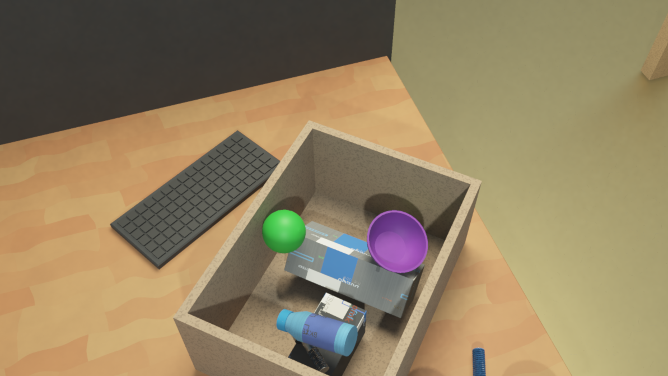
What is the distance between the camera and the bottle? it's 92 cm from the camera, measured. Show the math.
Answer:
Distance from the camera ≈ 92.0 cm, as given
There's nothing to calculate: the depth is 92.0 cm.
